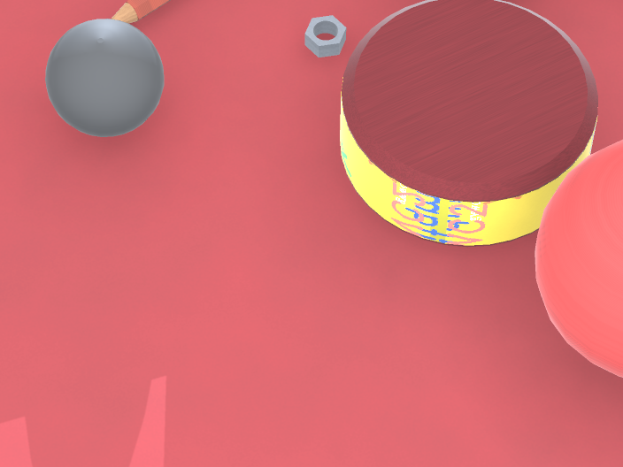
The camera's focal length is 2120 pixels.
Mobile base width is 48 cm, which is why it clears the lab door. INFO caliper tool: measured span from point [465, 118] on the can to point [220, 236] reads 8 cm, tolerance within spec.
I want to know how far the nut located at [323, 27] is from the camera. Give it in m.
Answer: About 0.667 m
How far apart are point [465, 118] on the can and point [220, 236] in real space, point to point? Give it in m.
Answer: 0.08 m
